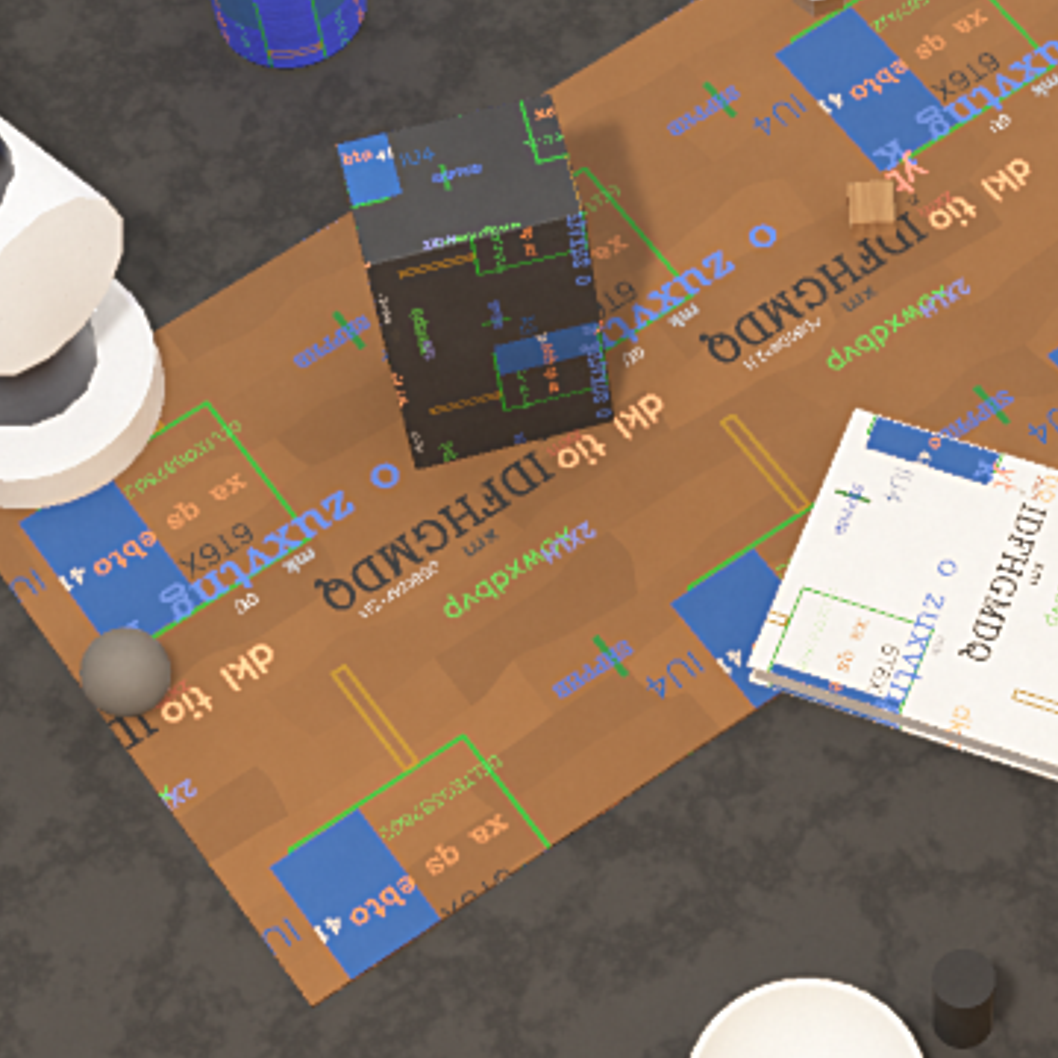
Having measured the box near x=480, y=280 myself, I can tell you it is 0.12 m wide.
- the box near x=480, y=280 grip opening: 0.12 m
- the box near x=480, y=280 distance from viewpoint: 2.06 m
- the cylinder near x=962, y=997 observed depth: 1.99 m
